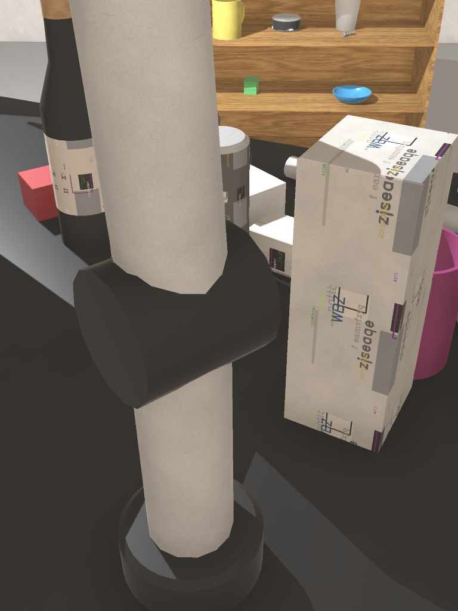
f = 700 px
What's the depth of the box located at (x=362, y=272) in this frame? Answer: 39.9 cm
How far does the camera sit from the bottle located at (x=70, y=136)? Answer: 61.6 cm
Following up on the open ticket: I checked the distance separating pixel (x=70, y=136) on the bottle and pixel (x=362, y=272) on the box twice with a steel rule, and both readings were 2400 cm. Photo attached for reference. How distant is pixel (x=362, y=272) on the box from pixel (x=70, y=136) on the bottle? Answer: I think there's been a mix-up: it looks like 33.4 cm, not 2400 cm.
